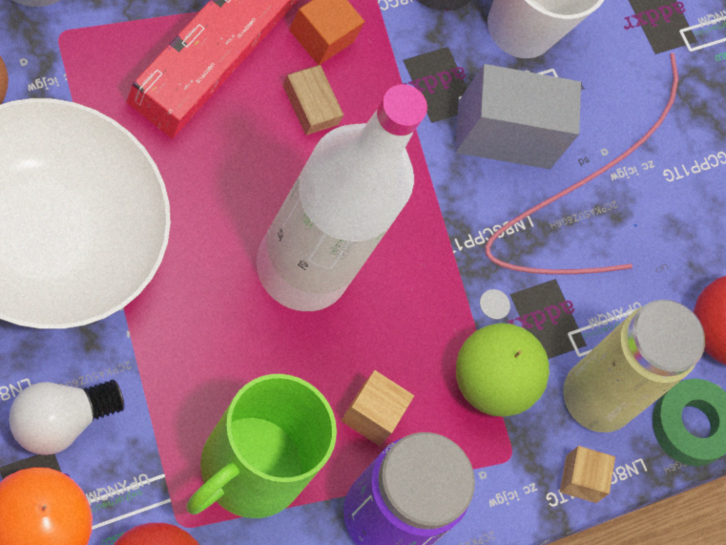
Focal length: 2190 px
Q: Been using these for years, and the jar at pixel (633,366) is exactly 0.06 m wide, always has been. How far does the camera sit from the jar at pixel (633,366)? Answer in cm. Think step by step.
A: Actual size = 6.0 cm (your figure)
Edge pixels: (607, 336), (661, 395)
Size in the image = sqrt((661 - 607)^2 + (395 - 336)^2) = 80 px
Distance from the camera = focal length * actual size / size in the image = 2190 * 6.0 / 80 = 164.2 cm
